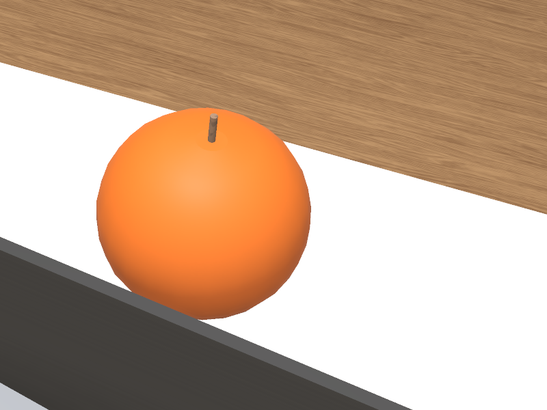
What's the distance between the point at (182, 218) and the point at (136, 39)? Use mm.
1258
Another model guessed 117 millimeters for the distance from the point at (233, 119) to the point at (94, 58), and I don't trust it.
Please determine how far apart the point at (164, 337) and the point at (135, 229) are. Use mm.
61
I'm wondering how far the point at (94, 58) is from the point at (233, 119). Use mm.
1199
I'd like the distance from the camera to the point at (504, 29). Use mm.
1704
